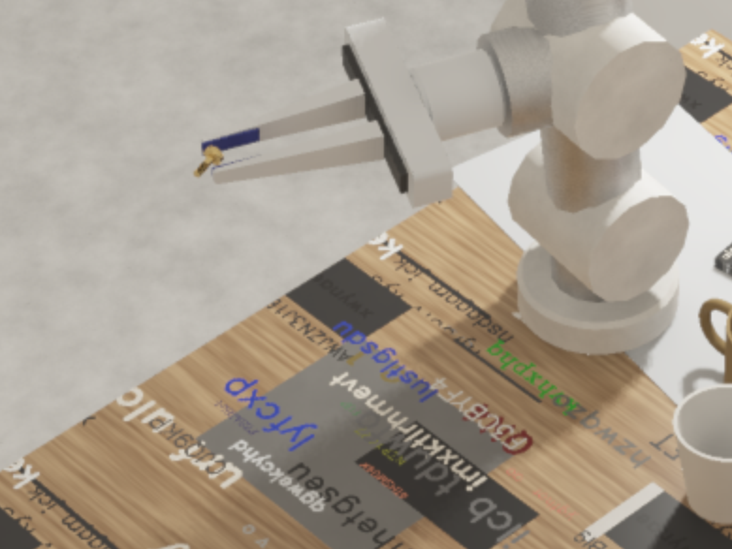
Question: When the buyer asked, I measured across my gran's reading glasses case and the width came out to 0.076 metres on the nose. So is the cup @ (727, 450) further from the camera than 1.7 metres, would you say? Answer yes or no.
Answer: yes

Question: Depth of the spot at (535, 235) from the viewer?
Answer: about 2.71 metres

